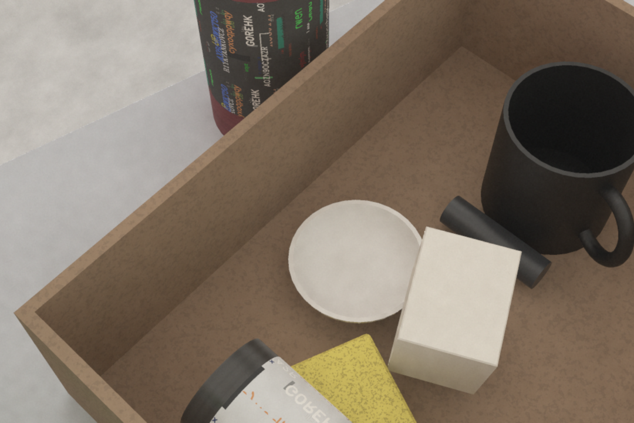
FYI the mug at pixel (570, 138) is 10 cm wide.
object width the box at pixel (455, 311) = 6 cm
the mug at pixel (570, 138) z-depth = 75 cm
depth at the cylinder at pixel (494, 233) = 70 cm
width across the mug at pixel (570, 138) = 10 cm
